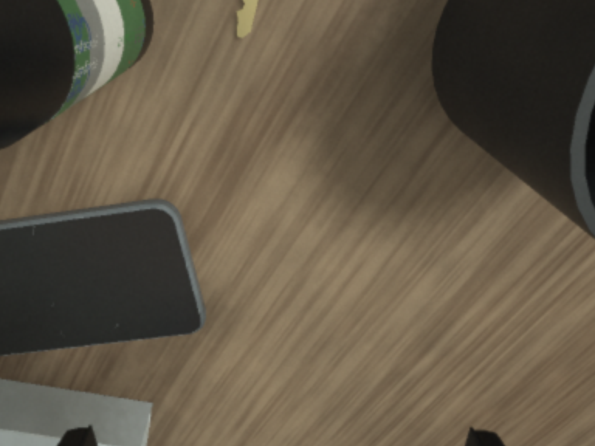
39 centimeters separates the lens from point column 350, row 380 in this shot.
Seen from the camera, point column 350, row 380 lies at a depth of 39 centimeters.
